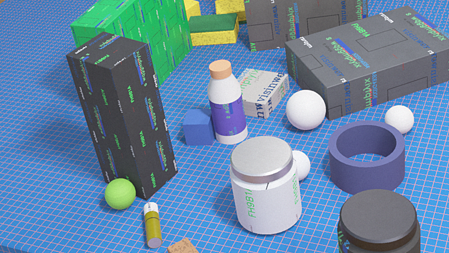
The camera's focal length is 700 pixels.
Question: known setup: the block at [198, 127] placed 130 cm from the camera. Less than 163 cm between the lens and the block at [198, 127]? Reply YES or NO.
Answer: YES

